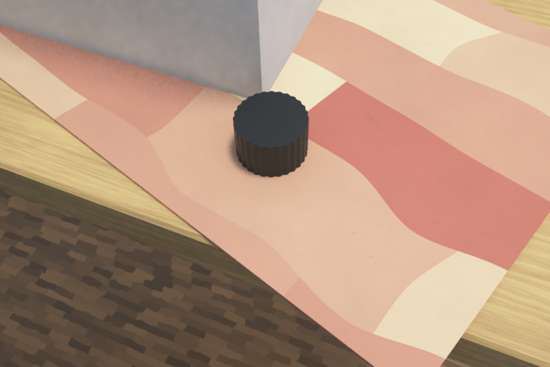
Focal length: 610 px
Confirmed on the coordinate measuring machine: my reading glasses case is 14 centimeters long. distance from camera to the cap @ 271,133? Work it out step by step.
Actual size ≈ 3.5 cm
Edge pixels: (234, 134), (308, 134)
Apparent size = 308 - 234 = 74 px
Distance from the camera = focal length * actual size / apparent size = 610 * 3.5 / 74 = 28.9 cm
